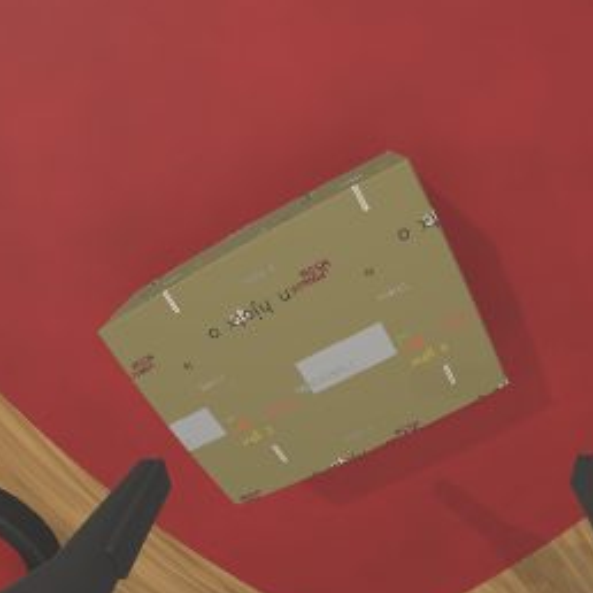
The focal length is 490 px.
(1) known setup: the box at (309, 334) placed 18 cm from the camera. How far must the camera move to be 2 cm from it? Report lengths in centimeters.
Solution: 16 cm
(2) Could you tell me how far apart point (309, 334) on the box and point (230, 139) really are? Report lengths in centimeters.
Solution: 9.1 cm
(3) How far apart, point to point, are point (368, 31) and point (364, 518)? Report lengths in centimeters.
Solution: 26.4 cm
